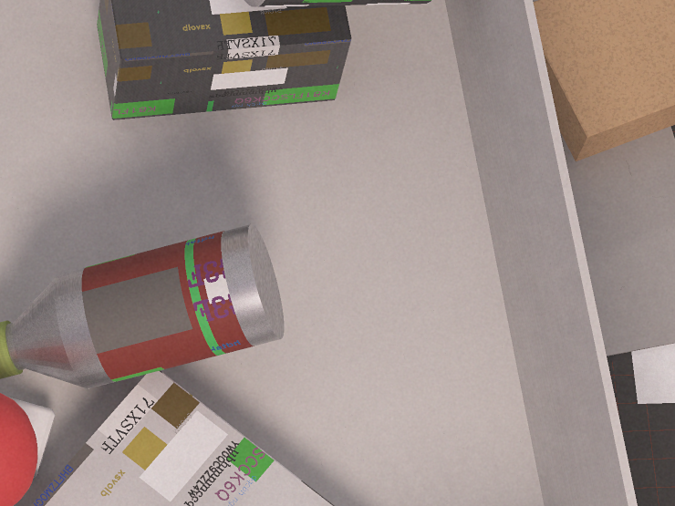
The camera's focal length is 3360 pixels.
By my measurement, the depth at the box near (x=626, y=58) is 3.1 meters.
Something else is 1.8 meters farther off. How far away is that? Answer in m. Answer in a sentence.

It works out to 4.9 meters.

